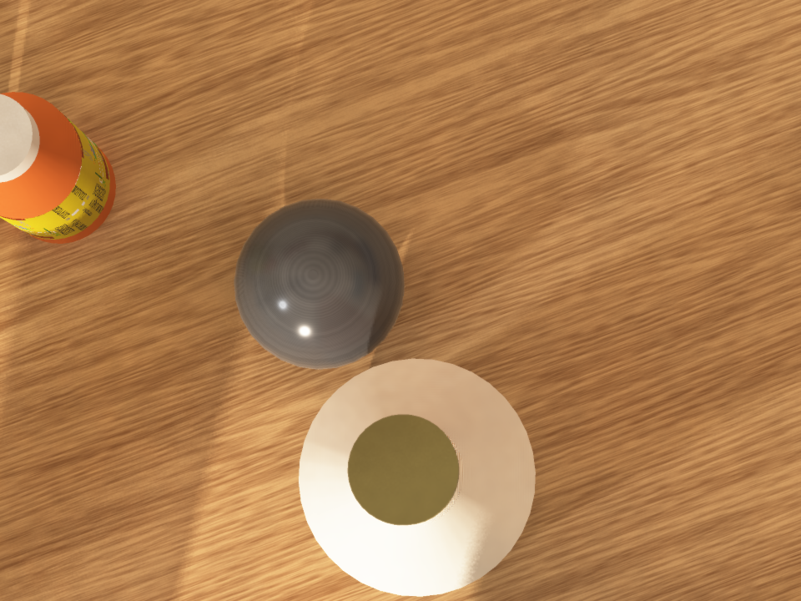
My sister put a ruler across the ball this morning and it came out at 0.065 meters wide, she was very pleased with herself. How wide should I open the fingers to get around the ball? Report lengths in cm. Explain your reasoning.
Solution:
True size ~ 6.5 cm (given)
Answer: 6.5 cm
